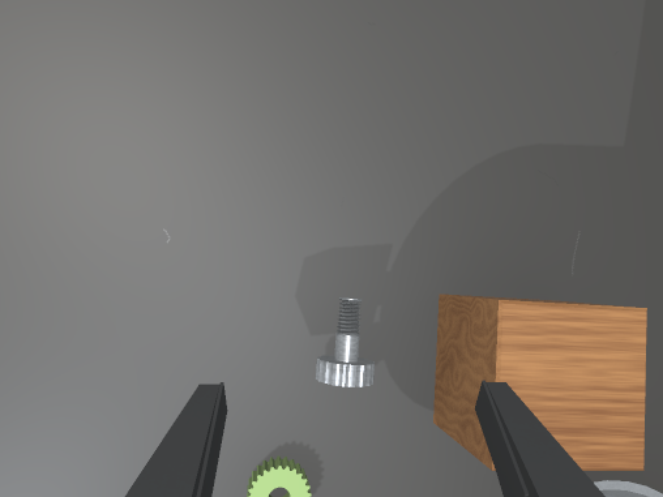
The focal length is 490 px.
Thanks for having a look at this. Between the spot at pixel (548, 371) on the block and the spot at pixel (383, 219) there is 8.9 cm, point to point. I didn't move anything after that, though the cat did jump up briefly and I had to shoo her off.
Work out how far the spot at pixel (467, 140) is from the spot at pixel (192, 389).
Approximately 16 cm.
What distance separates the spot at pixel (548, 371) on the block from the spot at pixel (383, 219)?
8.9 cm.
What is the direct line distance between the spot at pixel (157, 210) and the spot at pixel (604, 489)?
Approximately 21.3 cm.
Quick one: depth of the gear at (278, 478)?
Approximately 19.1 cm.
